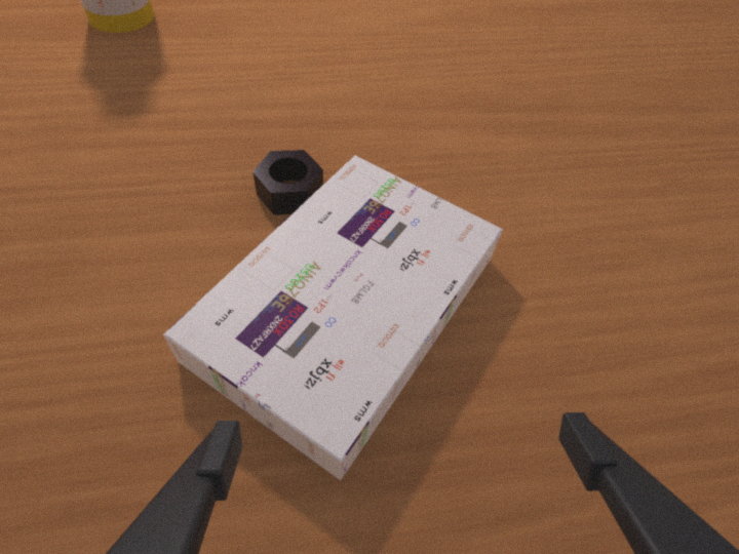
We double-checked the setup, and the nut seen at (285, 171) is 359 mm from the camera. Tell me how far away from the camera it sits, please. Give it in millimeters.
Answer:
359
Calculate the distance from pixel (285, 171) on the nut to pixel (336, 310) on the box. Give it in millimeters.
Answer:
136
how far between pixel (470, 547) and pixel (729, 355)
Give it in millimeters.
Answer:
198
